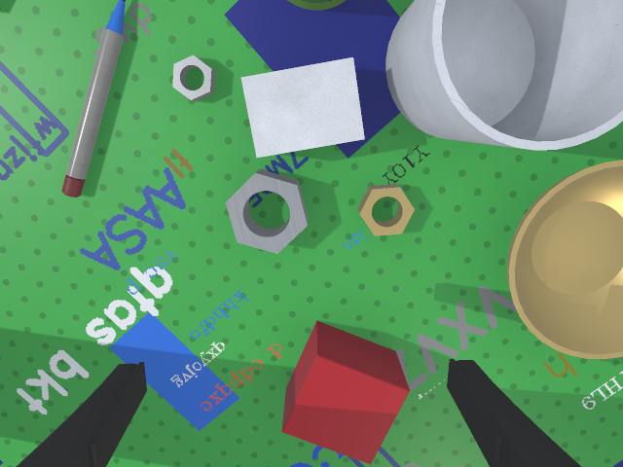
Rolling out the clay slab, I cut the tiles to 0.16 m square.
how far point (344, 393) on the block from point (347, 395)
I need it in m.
0.002

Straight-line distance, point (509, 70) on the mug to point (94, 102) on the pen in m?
0.216

